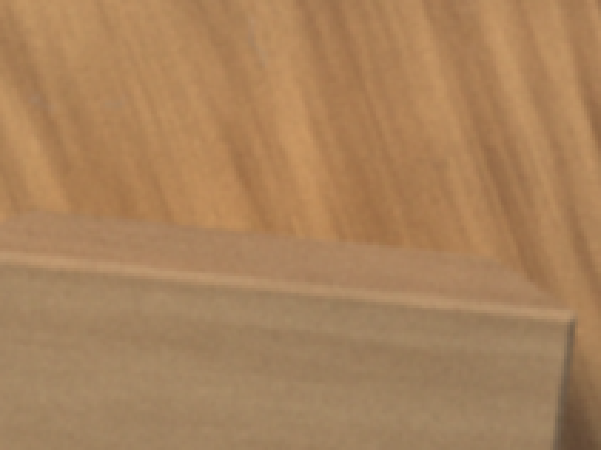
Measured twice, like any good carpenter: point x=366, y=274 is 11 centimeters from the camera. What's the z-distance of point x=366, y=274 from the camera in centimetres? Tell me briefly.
You said it's 11 centimetres.

